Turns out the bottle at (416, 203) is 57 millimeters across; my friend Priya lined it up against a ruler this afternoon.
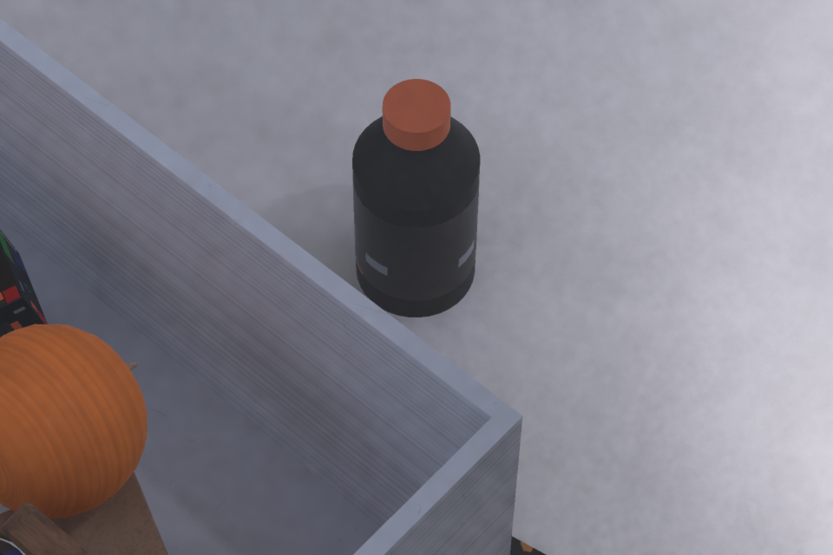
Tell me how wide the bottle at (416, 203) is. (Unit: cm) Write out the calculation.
Physical span = 5.7 cm (given)
So the width is 5.7 cm.
